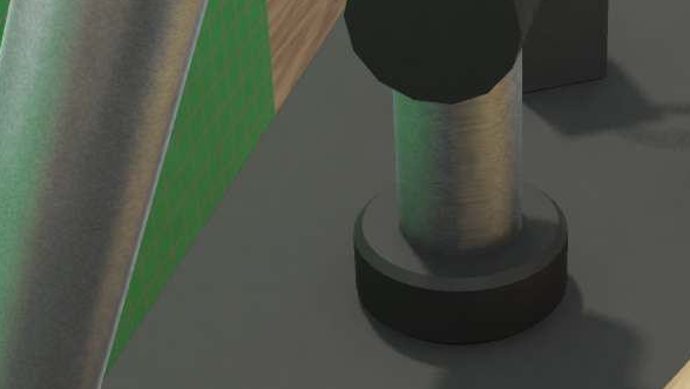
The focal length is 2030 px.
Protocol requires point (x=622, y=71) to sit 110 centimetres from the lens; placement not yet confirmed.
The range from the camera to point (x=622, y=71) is 105.9 centimetres.
